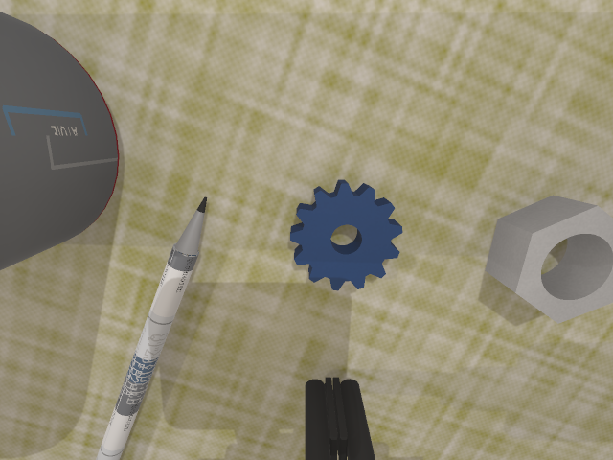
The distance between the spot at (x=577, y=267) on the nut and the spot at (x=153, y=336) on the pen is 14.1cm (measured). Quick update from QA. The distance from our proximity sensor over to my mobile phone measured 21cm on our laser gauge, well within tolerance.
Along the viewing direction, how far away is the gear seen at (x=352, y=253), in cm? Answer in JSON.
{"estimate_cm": 10.1}

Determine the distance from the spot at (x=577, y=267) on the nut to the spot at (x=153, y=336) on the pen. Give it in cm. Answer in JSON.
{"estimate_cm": 14.1}

